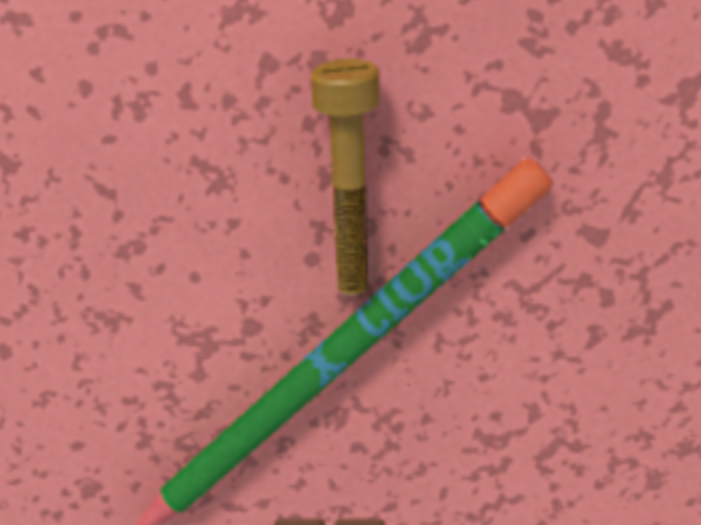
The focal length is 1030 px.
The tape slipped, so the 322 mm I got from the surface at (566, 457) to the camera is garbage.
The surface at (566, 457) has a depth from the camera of 229 mm.
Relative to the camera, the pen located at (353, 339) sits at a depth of 199 mm.
